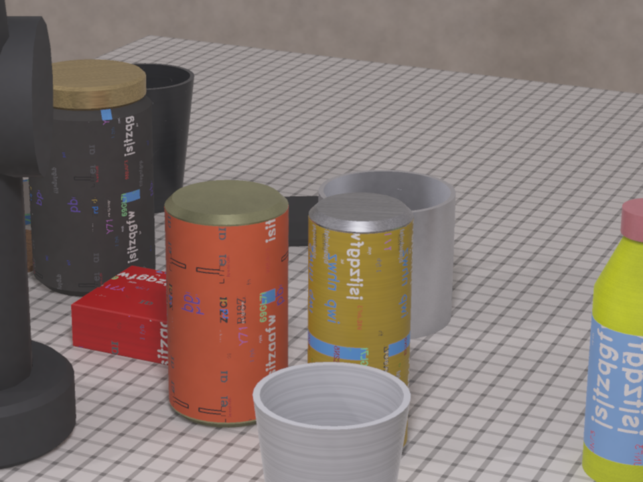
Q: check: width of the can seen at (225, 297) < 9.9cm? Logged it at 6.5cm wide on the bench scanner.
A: Yes
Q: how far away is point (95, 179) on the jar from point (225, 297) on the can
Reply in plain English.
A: It comes to 20.6cm.
